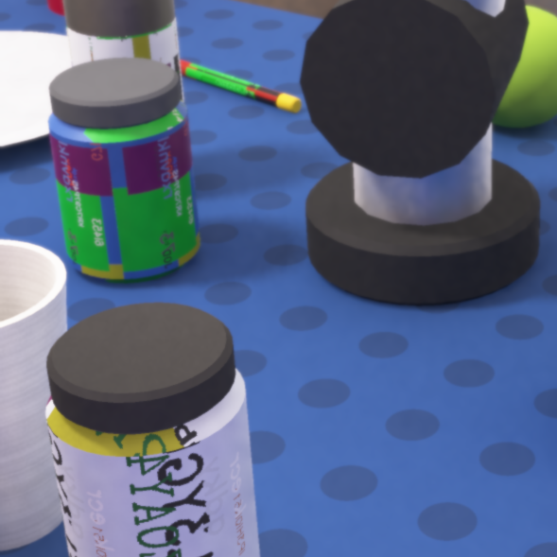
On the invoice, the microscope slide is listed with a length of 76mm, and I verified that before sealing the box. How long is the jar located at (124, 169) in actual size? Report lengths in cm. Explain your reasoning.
Distance from the camera ≈ 73.6 cm
Opposite edges: (111, 58), (134, 282)
Span in the image = √((134 - 111)² + (282 - 58)²) = 225 px
Focal length ≈ 1420 px
True span = distance from the camera · span in the image / focal length = 73.6 · 225 / 1420 = 11.7 cm
